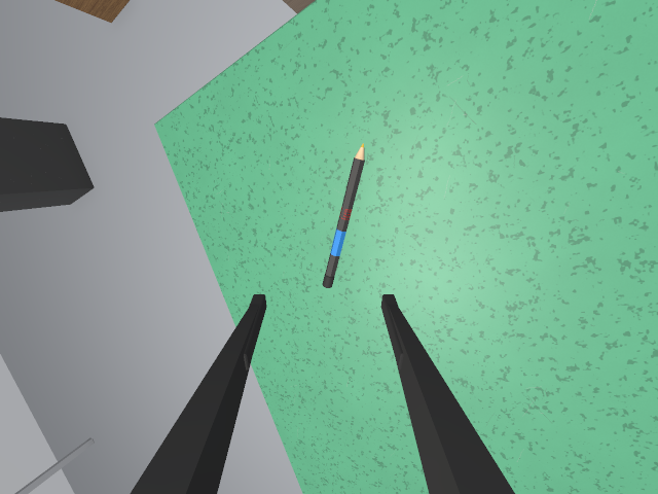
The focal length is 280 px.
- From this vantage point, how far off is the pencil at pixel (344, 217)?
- About 8.7 in
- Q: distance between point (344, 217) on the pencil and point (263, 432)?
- About 62.3 in
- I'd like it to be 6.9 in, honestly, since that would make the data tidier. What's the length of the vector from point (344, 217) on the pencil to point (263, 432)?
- About 62.3 in
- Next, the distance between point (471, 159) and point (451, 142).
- About 0.7 in
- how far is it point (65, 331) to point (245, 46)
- About 96.7 in
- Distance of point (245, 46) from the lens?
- About 36.2 in
